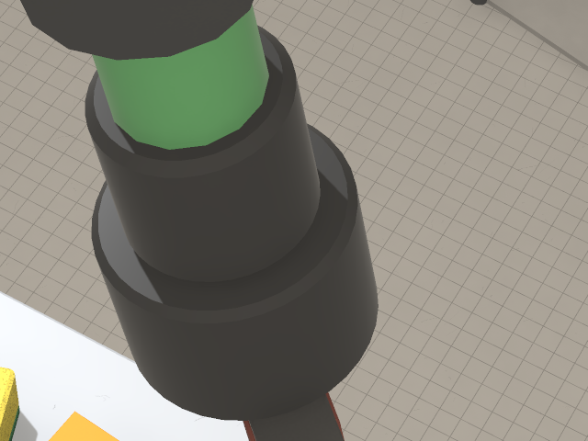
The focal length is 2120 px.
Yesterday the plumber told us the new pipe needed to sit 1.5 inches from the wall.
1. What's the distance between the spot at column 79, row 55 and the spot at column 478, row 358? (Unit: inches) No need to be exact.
21 inches
